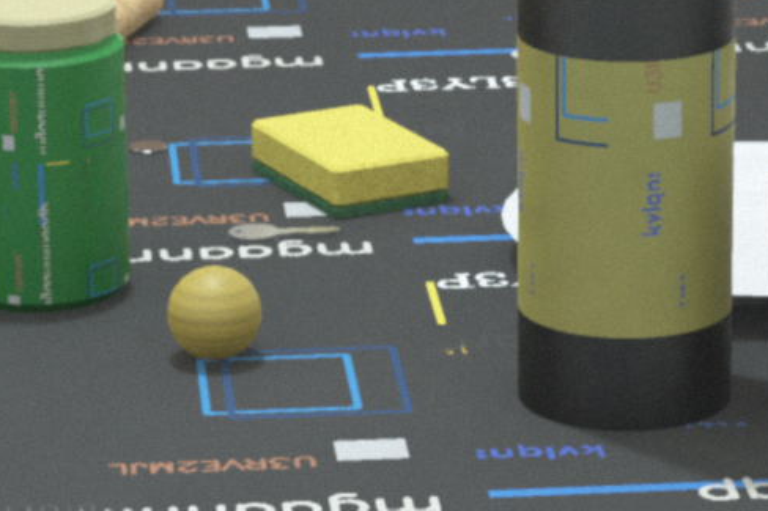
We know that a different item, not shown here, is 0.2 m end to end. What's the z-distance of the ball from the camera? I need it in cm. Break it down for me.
Actual size ≈ 3.9 cm
Opposite edges: (167, 312), (260, 312)
Apparent size = 260 − 167 = 93 px
Focal length ≈ 4300 px
Distance = focal length × actual size / apparent size = 4300 × 3.9 / 93 = 180.3 cm
